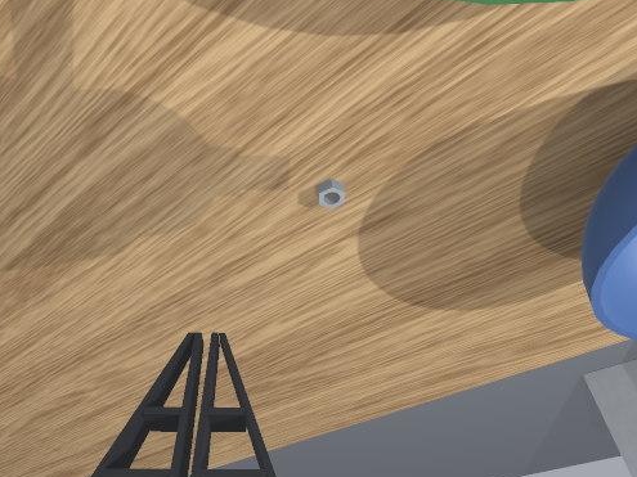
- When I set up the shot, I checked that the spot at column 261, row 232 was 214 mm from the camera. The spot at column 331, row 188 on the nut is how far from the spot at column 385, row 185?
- 25 mm
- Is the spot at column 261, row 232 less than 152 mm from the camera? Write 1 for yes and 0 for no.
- 0
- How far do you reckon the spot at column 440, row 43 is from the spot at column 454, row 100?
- 24 mm
